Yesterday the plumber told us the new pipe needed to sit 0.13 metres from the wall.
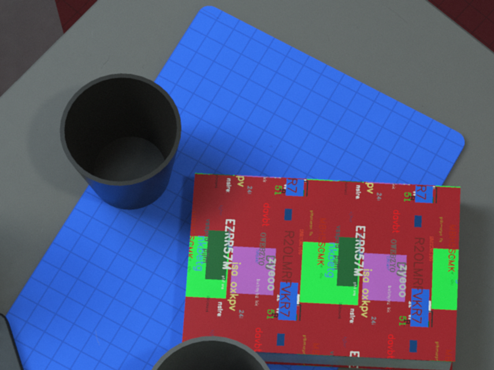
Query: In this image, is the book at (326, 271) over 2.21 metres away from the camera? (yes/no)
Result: no
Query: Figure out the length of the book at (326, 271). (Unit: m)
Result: That's around 0.18 metres.
